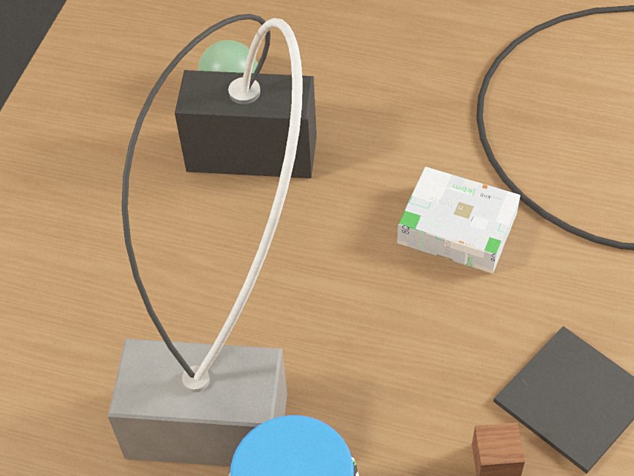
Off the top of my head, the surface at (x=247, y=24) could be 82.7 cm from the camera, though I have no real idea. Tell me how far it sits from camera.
114.5 cm
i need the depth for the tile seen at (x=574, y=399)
87.9 cm
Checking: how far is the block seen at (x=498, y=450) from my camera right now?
82.8 cm
